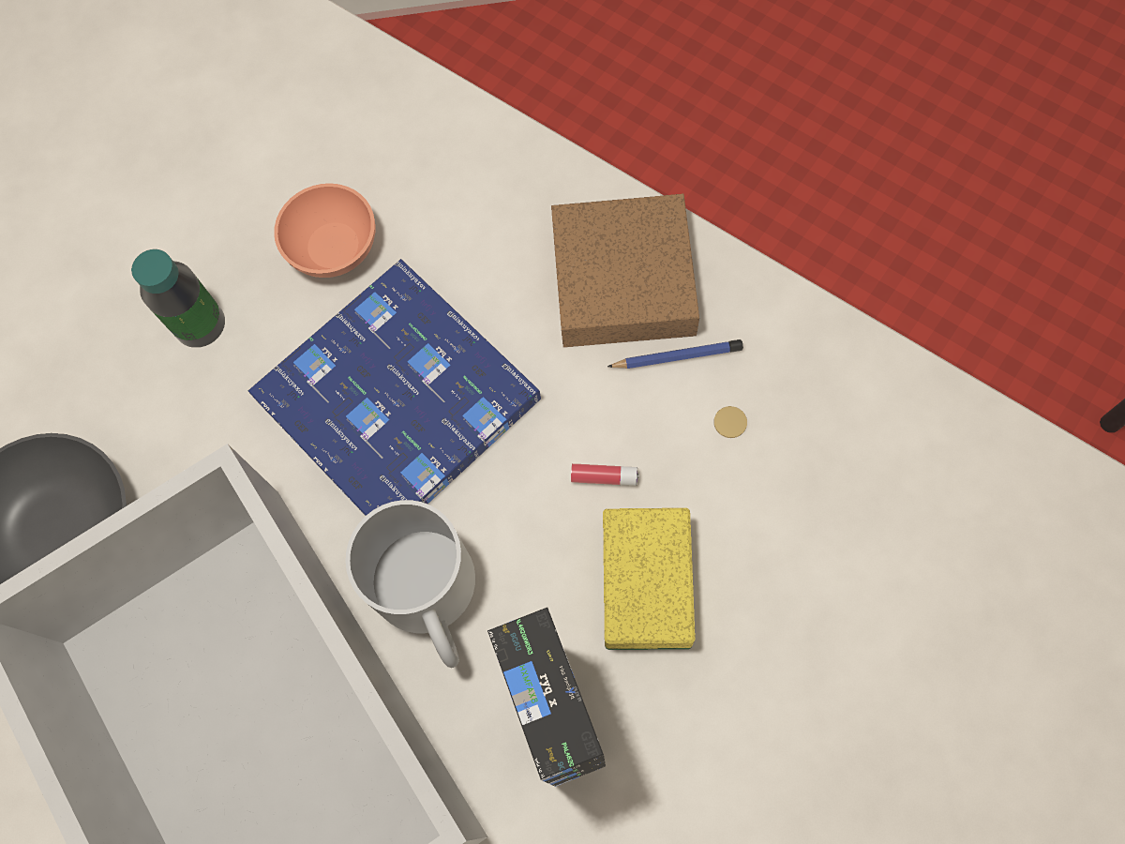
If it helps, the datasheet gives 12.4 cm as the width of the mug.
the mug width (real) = 12.4 cm
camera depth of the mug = 102.2 cm
